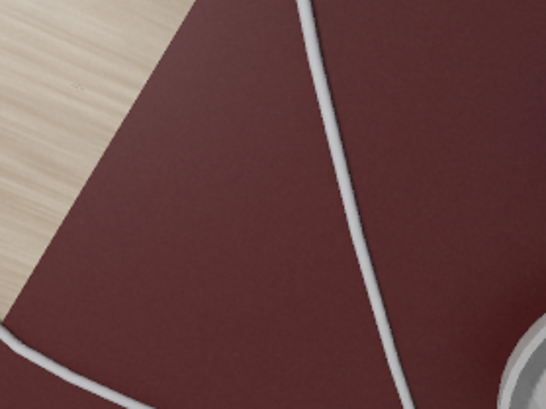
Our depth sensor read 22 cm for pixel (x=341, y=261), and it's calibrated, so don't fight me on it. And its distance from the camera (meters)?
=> 0.22 m.
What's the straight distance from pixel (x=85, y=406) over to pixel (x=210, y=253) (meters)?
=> Roughly 0.094 m.
